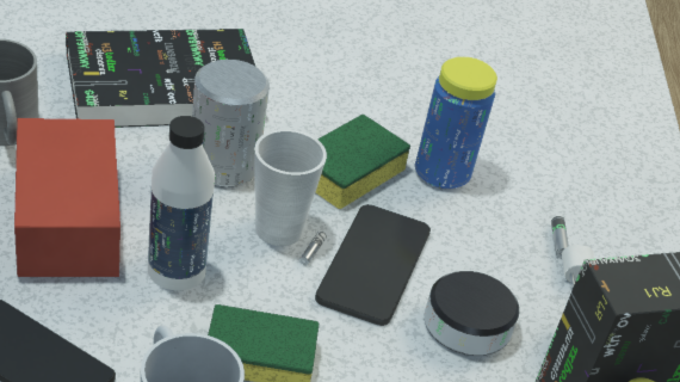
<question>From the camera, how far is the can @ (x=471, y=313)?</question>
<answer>1126 millimeters</answer>
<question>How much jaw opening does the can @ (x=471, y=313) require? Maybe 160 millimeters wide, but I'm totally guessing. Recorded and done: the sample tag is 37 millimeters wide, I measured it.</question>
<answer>83 millimeters</answer>
